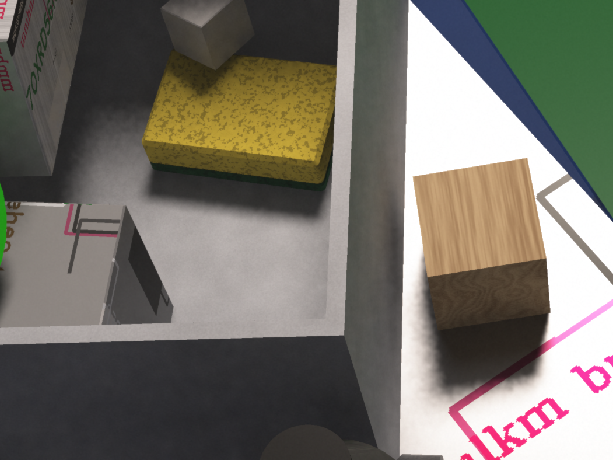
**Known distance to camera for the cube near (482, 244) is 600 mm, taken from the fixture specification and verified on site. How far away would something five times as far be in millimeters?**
3000 mm

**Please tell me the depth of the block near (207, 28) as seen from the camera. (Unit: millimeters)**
657 mm

